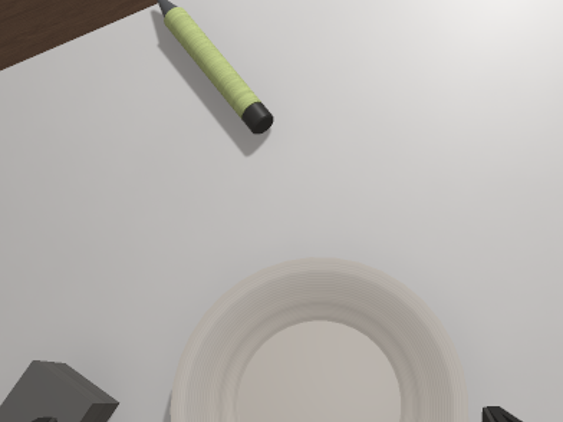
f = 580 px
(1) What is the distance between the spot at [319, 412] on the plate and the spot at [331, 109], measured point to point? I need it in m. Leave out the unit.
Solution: 0.201
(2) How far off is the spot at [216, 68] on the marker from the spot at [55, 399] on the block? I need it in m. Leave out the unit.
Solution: 0.234
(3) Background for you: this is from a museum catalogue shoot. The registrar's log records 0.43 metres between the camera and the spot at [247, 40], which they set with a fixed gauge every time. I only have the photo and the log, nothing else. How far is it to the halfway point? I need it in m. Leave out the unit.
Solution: 0.215
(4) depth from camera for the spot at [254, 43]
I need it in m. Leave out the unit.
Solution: 0.428
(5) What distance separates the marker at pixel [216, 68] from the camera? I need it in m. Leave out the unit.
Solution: 0.406
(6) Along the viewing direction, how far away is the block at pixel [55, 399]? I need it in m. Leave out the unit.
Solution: 0.336
